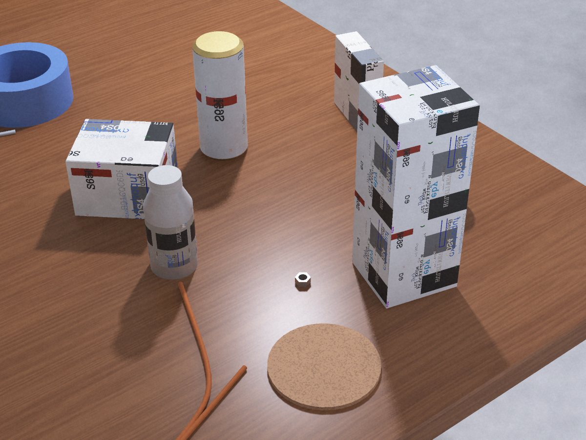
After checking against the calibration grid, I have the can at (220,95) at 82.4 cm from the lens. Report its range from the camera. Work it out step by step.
Distance from the camera = 82.4 cm (given)
So the depth is 82.4 cm.
